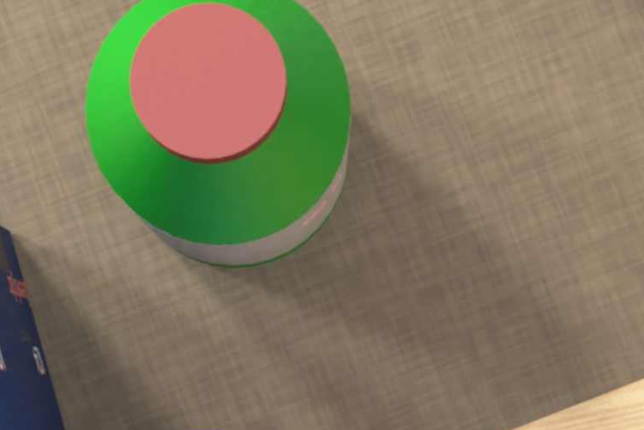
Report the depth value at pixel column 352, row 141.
73.1 cm.
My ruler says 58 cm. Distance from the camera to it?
58 cm.
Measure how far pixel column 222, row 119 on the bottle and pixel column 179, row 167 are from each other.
2.2 cm.
